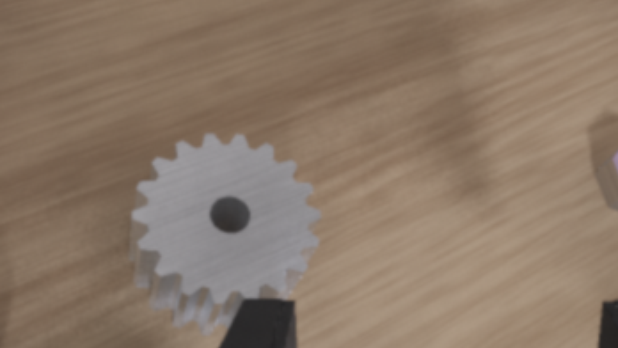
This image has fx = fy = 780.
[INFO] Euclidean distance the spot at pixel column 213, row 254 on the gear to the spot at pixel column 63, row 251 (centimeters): 3
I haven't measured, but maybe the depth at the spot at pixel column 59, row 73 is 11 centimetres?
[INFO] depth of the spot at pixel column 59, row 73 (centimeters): 17
